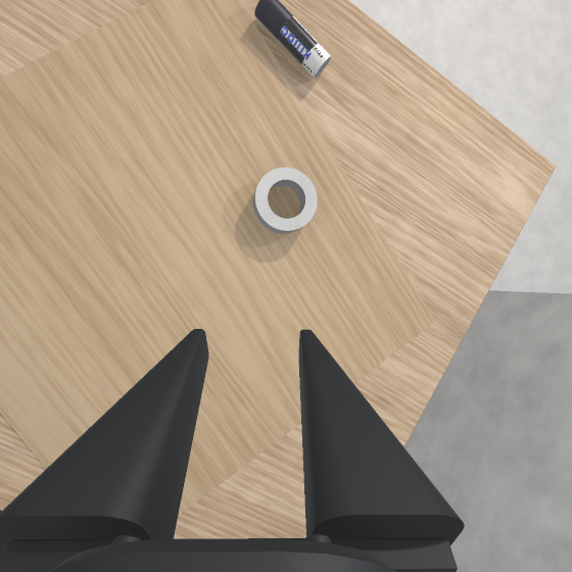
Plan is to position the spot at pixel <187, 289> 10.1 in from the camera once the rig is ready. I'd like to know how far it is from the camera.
11.6 in.

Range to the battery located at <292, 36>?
11.4 in.

